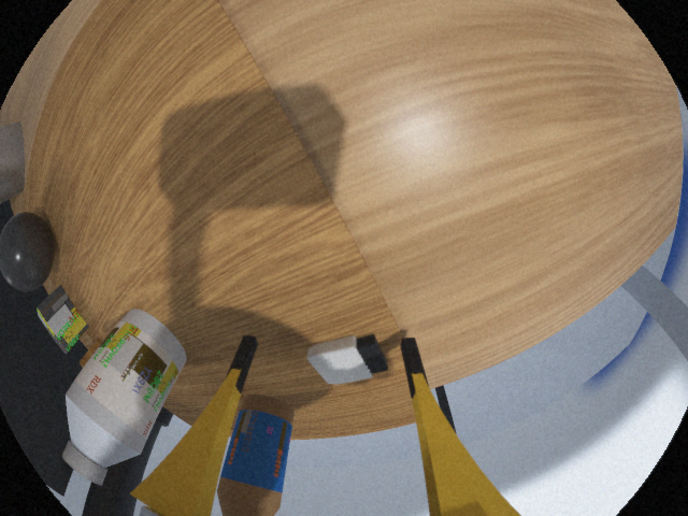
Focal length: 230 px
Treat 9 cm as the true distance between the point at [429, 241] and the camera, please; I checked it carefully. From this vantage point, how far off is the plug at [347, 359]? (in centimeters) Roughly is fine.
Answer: About 11 cm.
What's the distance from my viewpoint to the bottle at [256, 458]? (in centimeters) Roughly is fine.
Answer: About 11 cm.
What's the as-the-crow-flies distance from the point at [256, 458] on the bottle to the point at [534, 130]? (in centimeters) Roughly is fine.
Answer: About 23 cm.
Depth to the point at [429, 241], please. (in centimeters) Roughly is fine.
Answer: 9 cm.
